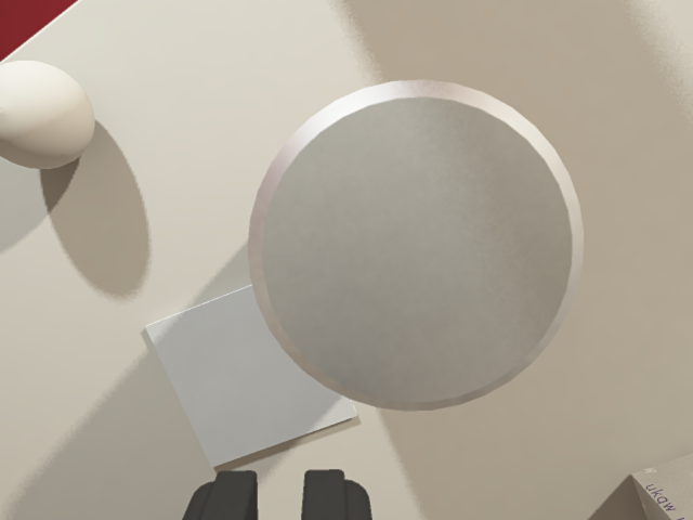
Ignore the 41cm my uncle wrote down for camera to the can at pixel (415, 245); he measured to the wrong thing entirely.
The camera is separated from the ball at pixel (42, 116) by 18.1cm.
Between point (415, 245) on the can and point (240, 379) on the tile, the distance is 14.7cm.
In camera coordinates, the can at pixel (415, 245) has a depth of 10.9cm.
